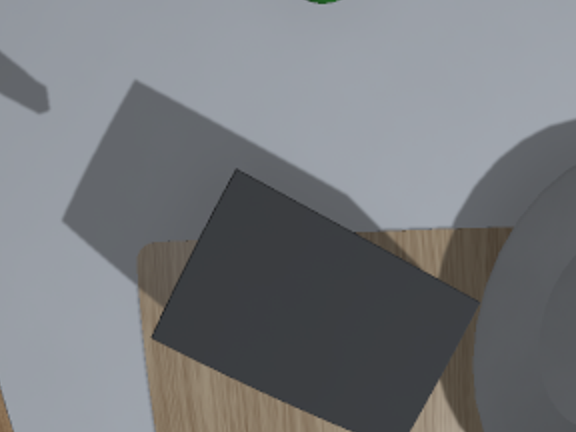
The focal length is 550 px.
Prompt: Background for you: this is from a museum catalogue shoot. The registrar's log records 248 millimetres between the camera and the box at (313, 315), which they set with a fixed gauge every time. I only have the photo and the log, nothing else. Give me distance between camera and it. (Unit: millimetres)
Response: 248 millimetres

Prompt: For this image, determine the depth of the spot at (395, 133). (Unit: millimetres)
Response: 315 millimetres

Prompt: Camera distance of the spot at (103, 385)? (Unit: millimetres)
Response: 304 millimetres

